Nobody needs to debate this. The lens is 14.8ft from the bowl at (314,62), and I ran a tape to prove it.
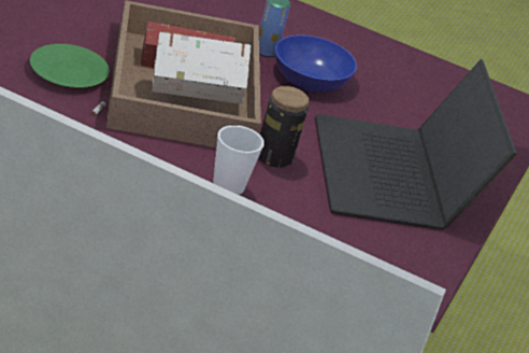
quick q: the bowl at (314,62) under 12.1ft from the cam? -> nope
